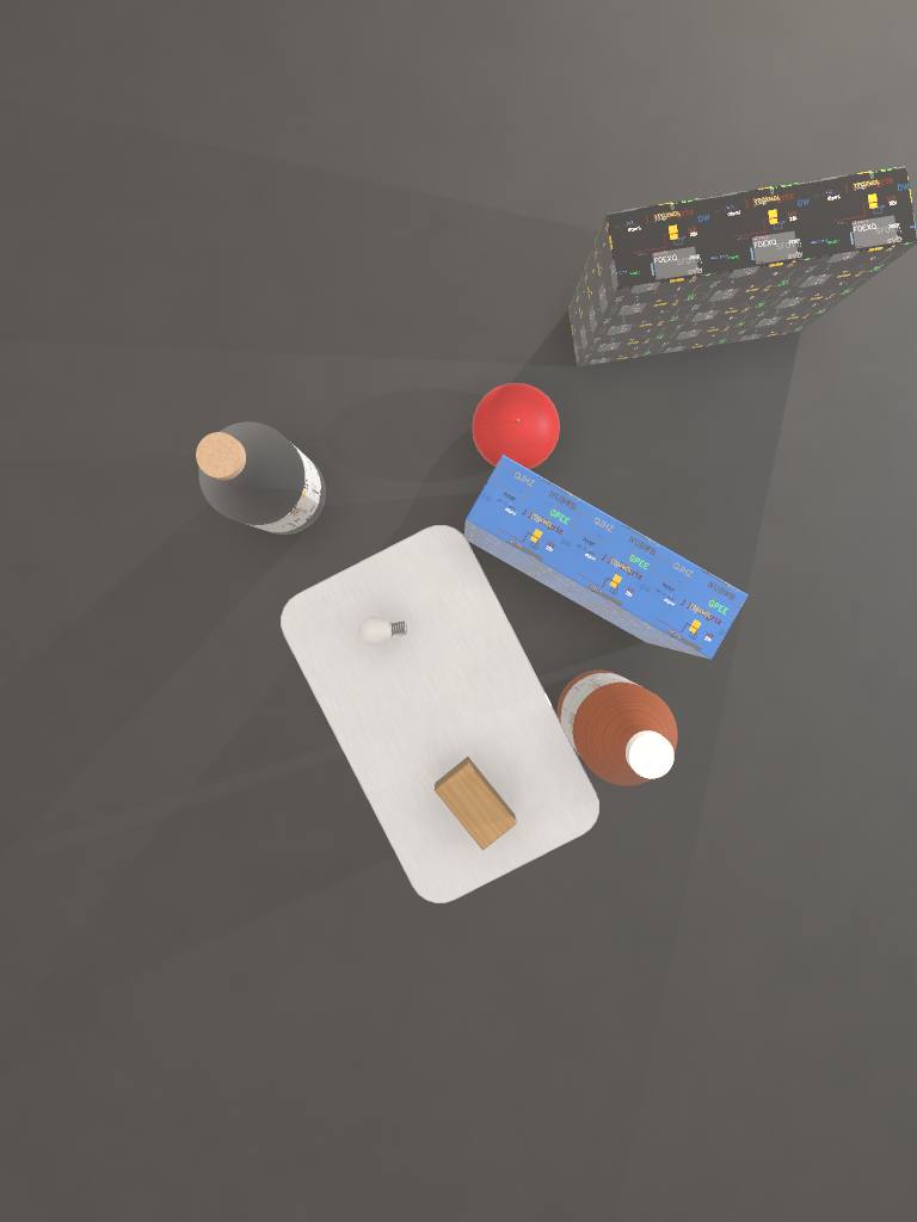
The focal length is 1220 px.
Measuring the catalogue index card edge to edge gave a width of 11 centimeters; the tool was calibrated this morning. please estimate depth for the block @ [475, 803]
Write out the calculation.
True size ≈ 3.5 cm
Edge pixels: (456, 818), (494, 788)
Size in pixels = √((494 - 456)² + (818 - 788)²) = 48 px
Depth = focal length × true size / size in pixels = 1220 × 3.5 / 48 = 89.0 cm
